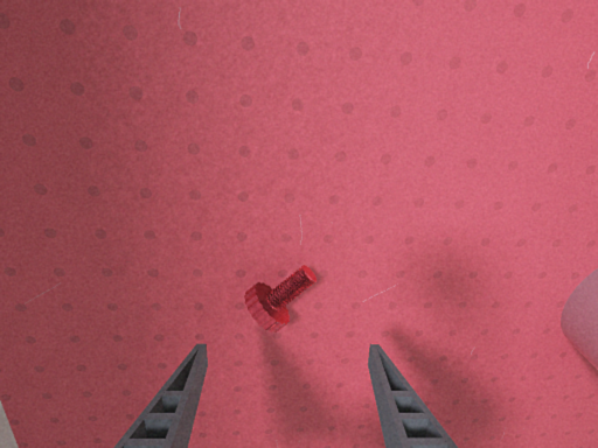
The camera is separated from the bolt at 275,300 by 21.5cm.
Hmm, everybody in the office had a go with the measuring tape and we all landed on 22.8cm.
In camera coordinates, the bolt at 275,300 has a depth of 22.8cm.
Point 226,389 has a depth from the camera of 28.7cm.
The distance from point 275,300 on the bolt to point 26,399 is 19.2cm.
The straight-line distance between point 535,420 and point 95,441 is 37.2cm.
